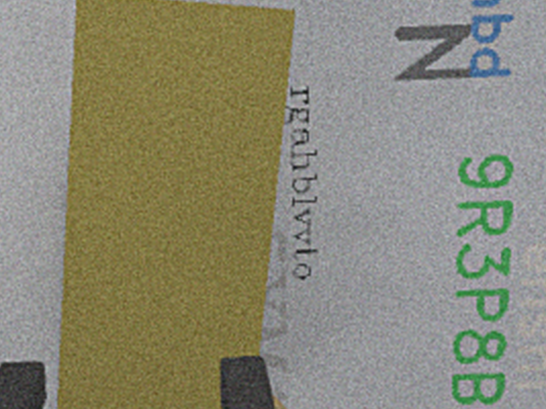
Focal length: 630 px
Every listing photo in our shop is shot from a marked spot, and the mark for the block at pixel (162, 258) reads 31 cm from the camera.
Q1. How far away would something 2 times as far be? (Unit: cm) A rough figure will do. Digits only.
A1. 62

